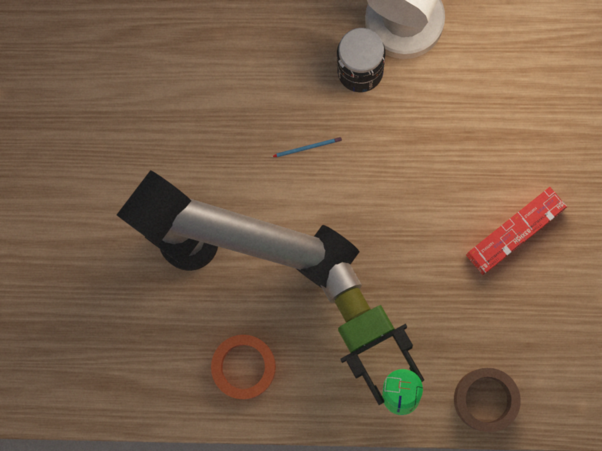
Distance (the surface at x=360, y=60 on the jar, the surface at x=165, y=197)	0.45 m
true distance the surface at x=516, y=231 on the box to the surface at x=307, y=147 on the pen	0.4 m
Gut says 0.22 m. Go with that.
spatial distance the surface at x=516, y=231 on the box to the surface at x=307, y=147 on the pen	0.4 m
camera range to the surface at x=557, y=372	1.74 m
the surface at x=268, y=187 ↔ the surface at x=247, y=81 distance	0.2 m
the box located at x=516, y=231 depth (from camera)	1.75 m
